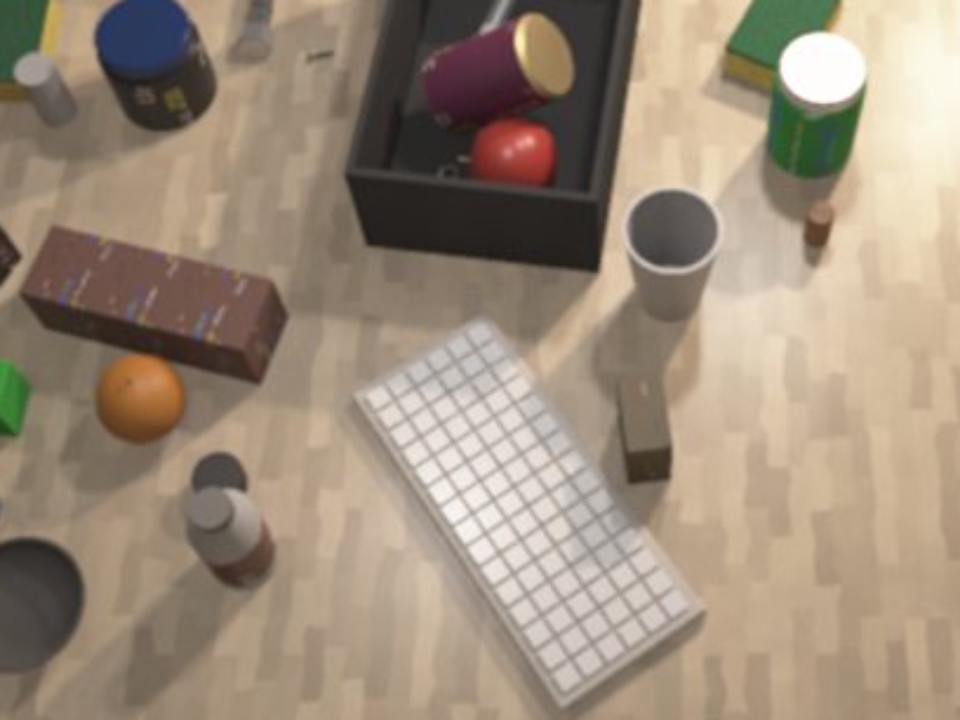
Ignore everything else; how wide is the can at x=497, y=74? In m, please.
approx. 0.07 meters
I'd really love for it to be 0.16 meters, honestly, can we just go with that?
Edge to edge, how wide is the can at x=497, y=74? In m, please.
approx. 0.07 meters
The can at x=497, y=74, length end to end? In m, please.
approx. 0.13 meters
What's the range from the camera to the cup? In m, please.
approx. 1.29 meters
